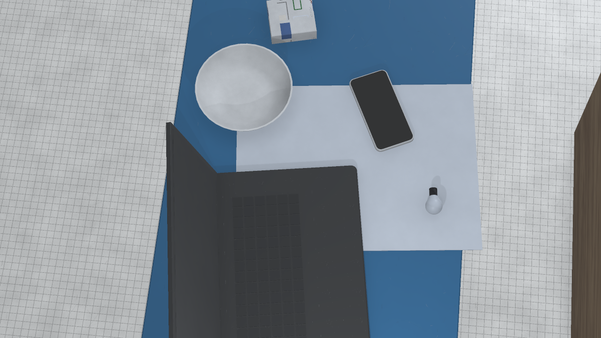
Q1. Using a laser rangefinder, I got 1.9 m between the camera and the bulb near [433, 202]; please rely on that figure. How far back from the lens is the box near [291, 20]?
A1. 2.03 m

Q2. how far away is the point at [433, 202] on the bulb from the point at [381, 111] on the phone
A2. 0.18 m

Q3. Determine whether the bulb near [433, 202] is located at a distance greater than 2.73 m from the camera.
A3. no

